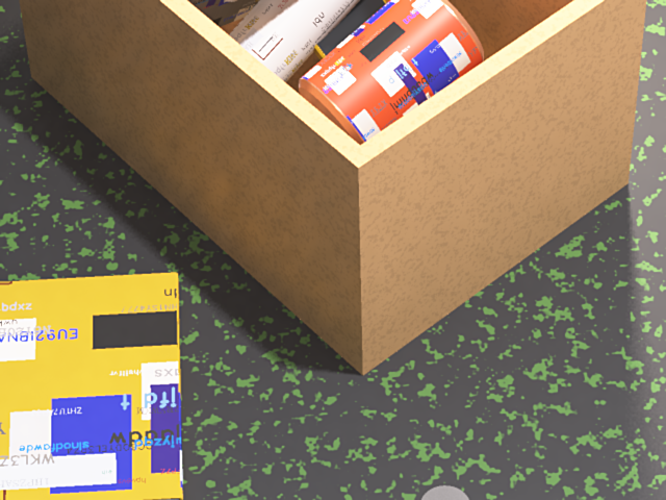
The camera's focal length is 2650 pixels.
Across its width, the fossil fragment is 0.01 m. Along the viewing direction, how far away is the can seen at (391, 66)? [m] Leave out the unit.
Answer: 1.76
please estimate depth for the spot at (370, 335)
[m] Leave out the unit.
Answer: 1.81
